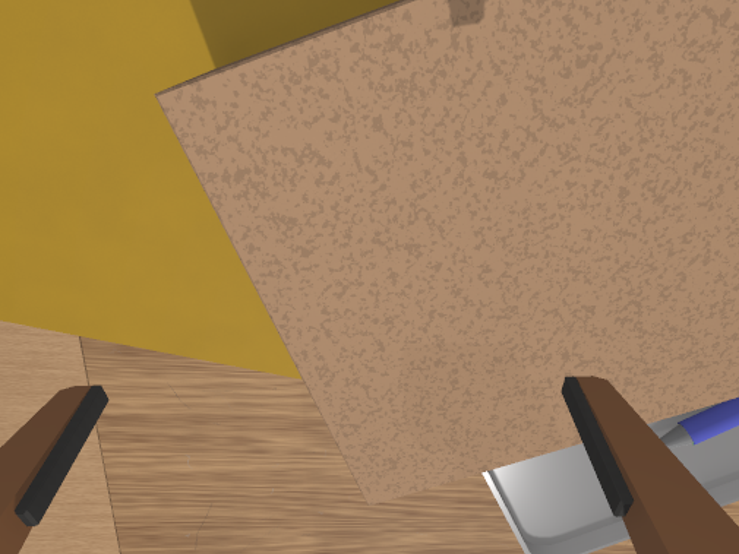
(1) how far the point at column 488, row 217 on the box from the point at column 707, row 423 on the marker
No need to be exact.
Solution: About 11 inches.
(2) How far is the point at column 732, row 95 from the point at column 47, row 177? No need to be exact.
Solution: Straight line: 10 inches.
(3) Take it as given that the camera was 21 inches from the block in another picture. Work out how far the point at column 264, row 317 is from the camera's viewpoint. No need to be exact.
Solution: Around 10 inches.
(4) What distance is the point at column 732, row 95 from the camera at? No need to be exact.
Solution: Its depth is about 6 inches.
